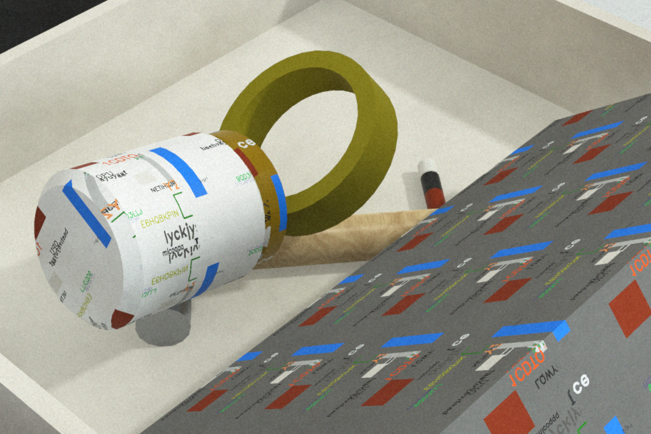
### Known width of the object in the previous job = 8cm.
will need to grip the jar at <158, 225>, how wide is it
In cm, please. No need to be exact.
approx. 7cm

